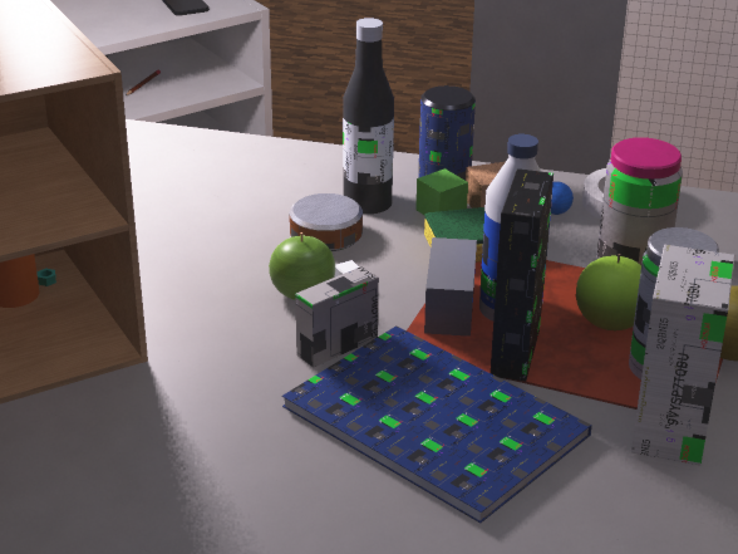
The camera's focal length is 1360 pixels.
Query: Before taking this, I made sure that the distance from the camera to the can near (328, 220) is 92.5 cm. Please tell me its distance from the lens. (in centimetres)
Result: 92.5 cm
